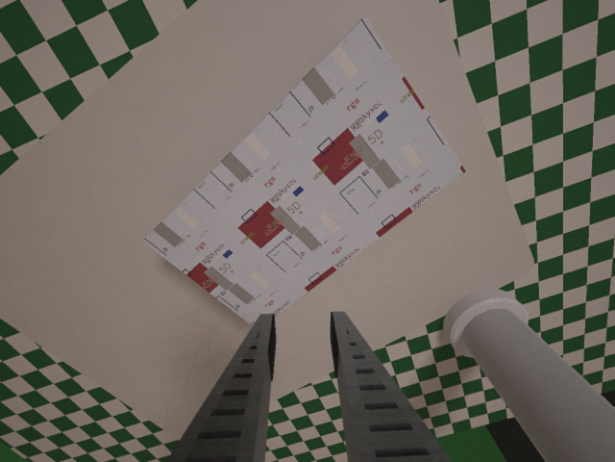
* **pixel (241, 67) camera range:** 227 millimeters
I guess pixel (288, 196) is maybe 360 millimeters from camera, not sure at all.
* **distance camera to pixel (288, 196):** 203 millimeters
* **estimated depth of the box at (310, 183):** 200 millimeters
